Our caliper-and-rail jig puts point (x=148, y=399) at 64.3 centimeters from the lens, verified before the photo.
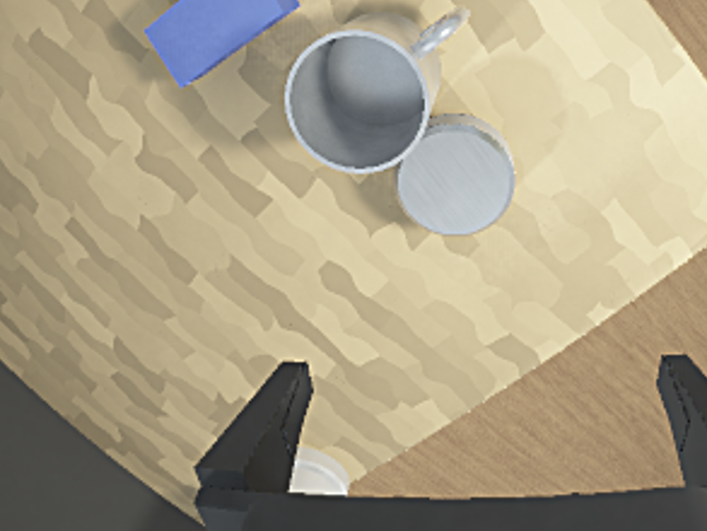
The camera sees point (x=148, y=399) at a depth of 64.3 centimeters.
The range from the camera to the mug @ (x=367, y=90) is 43.2 centimeters.
